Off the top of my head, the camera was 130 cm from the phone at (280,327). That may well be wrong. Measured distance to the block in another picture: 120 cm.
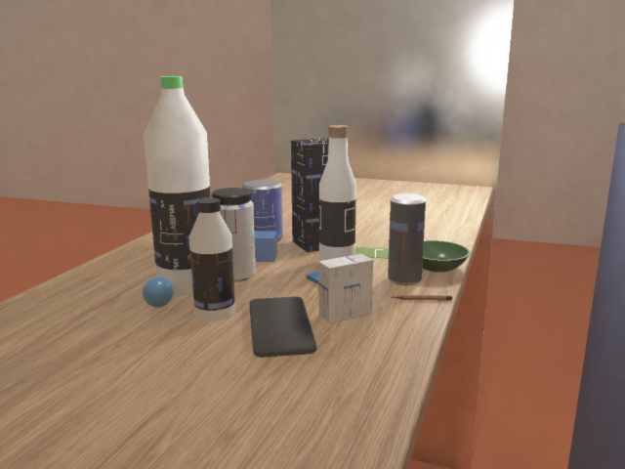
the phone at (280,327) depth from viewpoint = 74.1 cm
